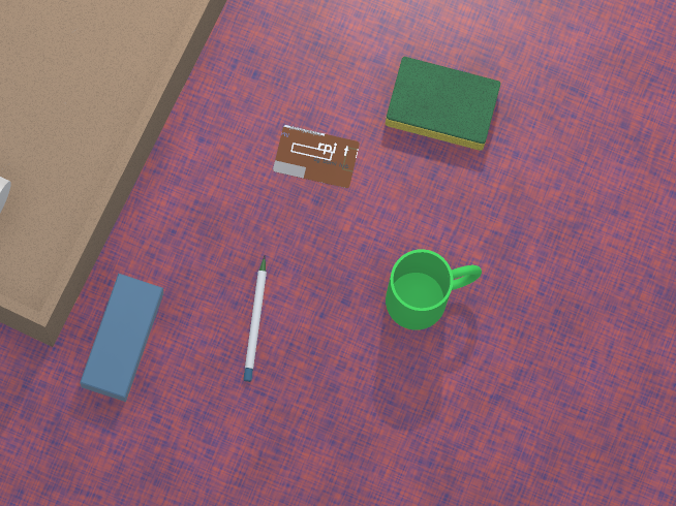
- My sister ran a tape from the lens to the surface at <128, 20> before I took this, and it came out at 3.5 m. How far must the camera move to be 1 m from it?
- 2.5 m
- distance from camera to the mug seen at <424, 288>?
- approx. 3.44 m
